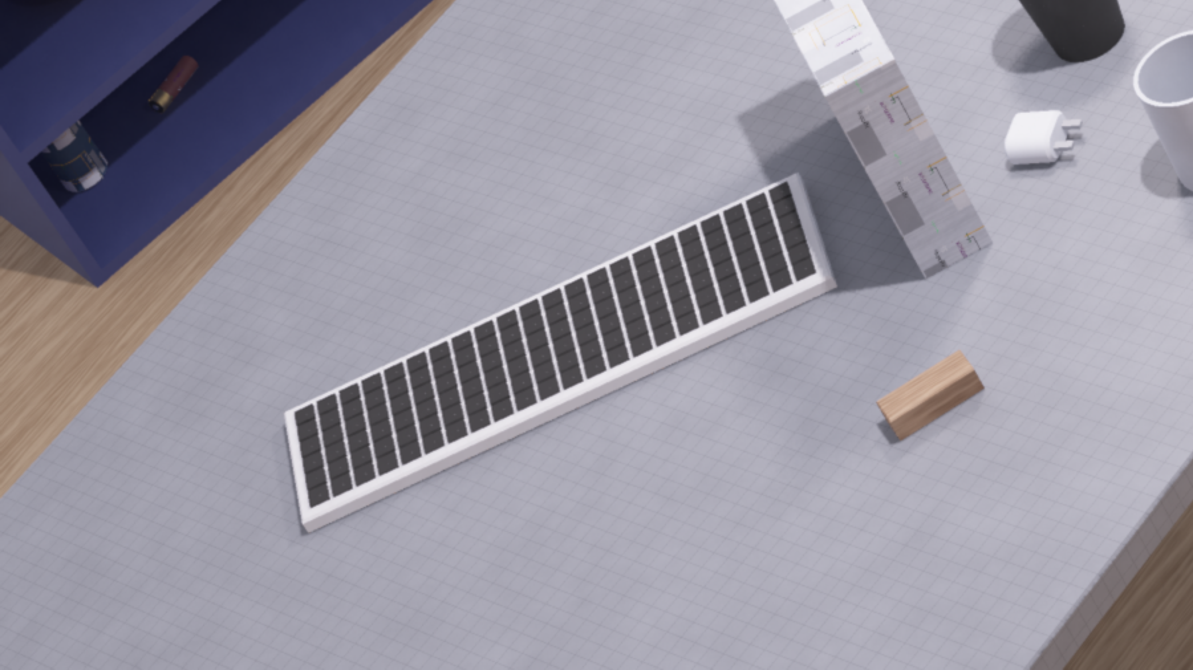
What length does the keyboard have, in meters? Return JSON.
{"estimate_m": 0.4}
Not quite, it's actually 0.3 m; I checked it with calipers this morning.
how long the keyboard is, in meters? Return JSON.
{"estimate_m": 0.3}
